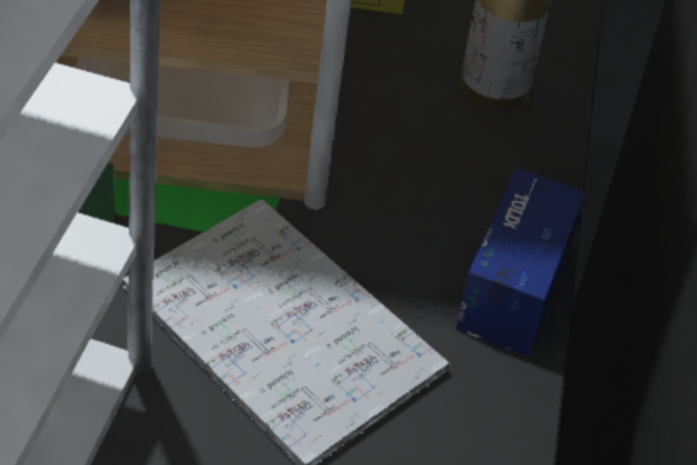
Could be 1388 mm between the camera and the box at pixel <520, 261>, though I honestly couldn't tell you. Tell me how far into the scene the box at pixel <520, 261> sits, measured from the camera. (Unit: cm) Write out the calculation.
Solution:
True size ≈ 14.7 cm
Endpoints: (488, 341), (550, 180)
Size in the image = √((550 − 488)² + (341 − 180)²) = 173 px
Focal length ≈ 1460 px
Depth = focal length × true size ÷ size in the image = 1460 × 14.7 ÷ 173 = 124.1 cm
